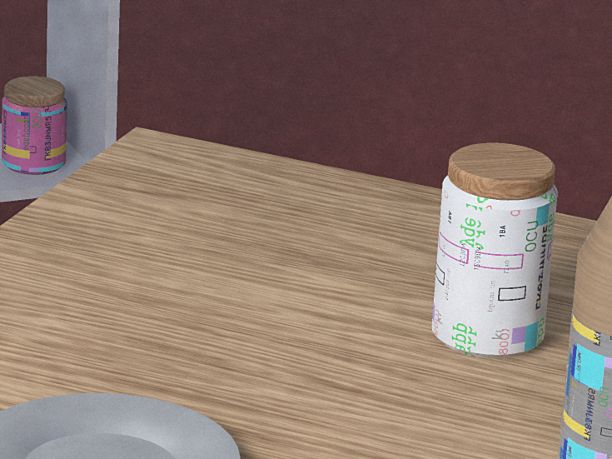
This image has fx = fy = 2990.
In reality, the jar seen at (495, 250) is 0.3 ft wide.
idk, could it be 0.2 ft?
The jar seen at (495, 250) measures 0.3 ft across.
